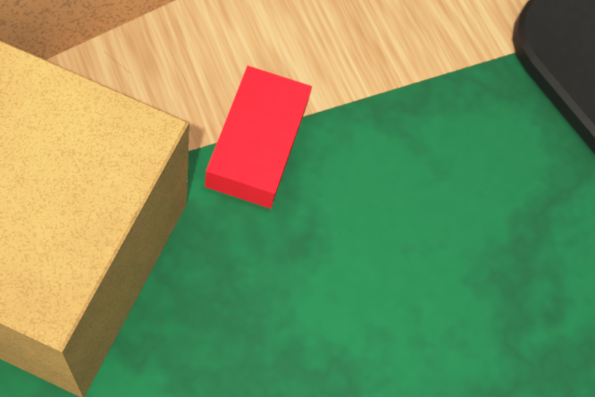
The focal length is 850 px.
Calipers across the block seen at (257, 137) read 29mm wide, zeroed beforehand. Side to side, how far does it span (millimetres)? 29 millimeters
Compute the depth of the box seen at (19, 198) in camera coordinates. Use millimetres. 269 millimeters
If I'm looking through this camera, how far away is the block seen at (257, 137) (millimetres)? 344 millimeters
